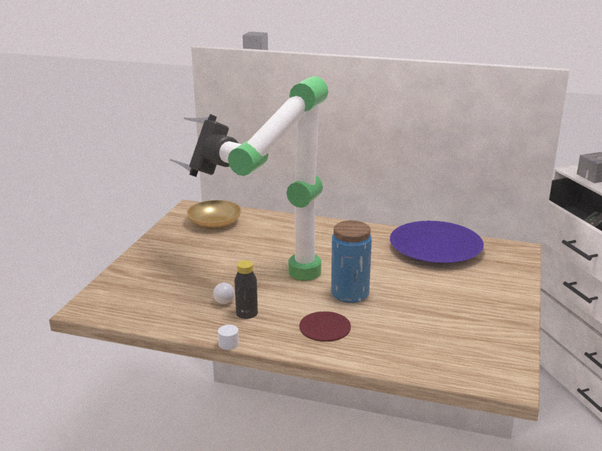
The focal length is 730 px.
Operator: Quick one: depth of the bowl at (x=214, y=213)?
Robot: 1.84 m.
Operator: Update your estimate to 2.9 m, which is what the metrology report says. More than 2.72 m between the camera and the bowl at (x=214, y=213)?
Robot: Yep.
